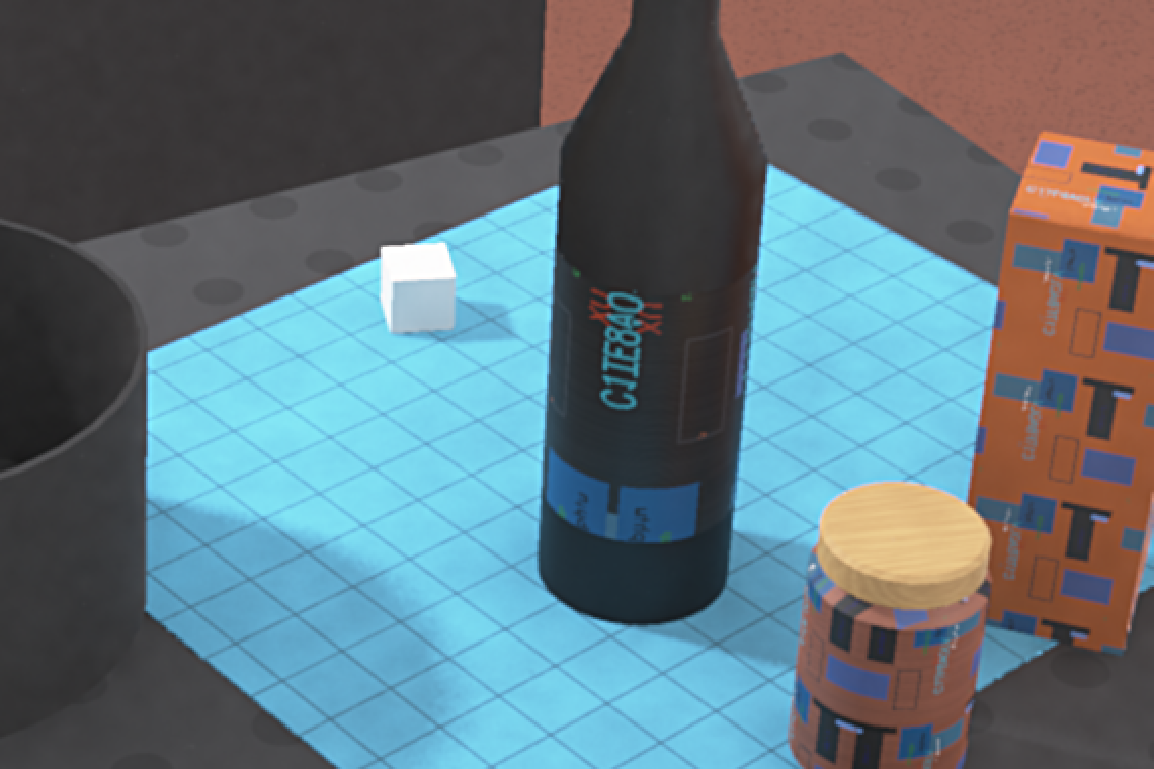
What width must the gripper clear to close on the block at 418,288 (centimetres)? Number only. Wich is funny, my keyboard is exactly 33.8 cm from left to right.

3.2

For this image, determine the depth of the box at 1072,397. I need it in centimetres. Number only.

110.6

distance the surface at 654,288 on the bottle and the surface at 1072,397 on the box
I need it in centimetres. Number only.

16.2

